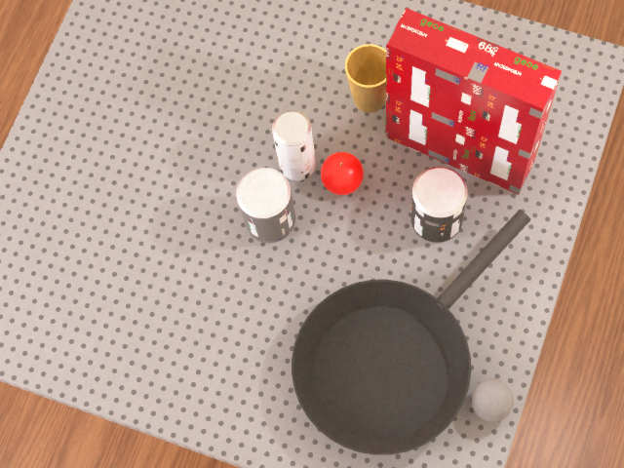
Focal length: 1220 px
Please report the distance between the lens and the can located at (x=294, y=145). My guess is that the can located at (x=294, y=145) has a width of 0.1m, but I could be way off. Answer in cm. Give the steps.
Real span ~ 5.1 cm
Edges: (276, 149), (312, 142)
Span in the image = sqrt((312 - 276)**2 + (149 - 142)**2) = 37 px
Distance = focal length * real span / span in the image = 1220 * 5.1 / 37 = 168.2 cm
